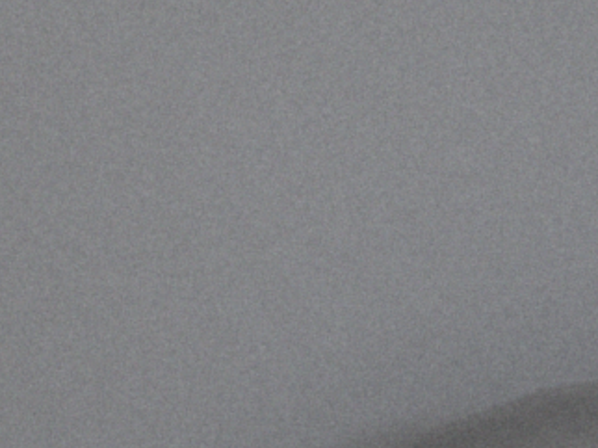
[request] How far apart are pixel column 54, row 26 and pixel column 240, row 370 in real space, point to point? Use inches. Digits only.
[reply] 2.7
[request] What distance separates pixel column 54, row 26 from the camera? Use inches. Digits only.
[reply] 7.9
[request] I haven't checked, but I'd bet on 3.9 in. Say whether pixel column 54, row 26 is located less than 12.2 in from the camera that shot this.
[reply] Yes.
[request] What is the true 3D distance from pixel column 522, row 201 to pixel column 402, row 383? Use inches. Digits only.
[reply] 1.4
